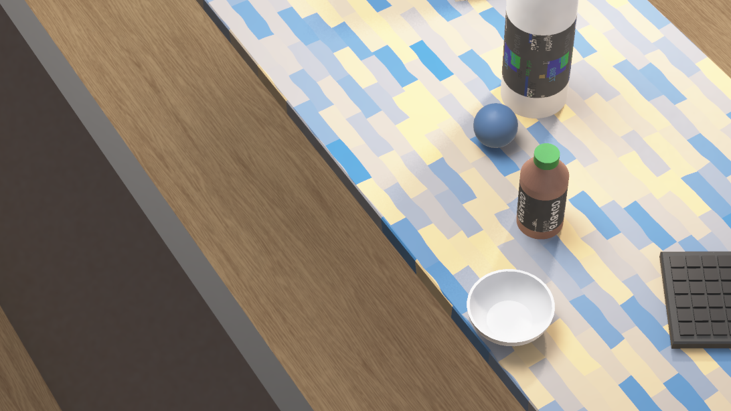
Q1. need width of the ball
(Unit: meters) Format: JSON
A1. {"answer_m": 0.06}

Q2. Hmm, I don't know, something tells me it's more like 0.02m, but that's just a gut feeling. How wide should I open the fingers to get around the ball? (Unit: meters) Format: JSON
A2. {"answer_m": 0.06}

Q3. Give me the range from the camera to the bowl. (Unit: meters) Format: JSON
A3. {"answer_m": 1.79}

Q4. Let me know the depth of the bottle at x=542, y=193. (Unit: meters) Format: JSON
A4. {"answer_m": 1.78}

